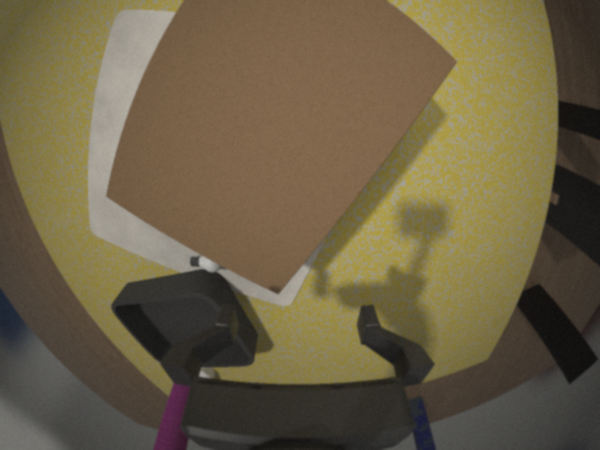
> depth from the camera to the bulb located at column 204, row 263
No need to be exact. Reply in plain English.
25cm, roughly.
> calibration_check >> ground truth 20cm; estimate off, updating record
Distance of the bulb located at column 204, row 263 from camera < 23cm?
Yes.
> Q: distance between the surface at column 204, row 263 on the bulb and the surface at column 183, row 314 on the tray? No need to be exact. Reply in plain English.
Straight line: 10cm.
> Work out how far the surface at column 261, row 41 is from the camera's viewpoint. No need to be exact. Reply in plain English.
The camera is 9cm from the surface at column 261, row 41.
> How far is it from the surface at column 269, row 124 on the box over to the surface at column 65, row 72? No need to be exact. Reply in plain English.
I get 23cm.
